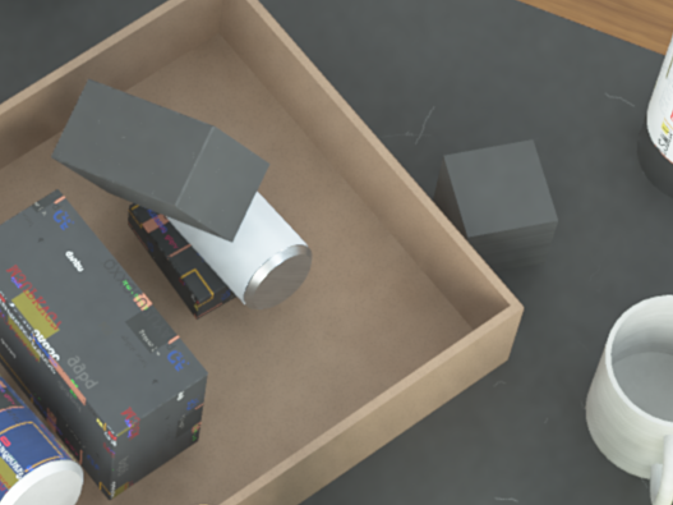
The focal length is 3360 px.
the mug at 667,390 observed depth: 7 feet
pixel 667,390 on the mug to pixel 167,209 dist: 1 foot
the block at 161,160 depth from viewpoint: 7 feet
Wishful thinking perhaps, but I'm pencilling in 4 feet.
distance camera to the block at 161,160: 7 feet
